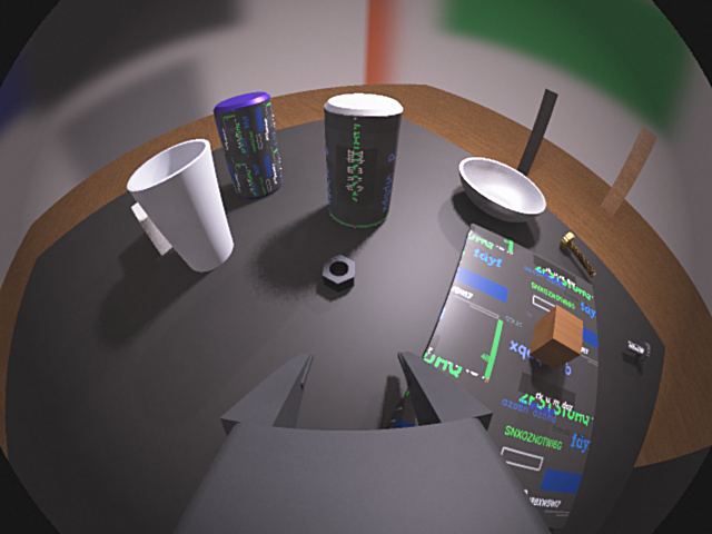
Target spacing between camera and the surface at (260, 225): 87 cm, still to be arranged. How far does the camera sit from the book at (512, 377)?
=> around 14 cm
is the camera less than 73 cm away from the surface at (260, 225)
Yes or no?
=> yes
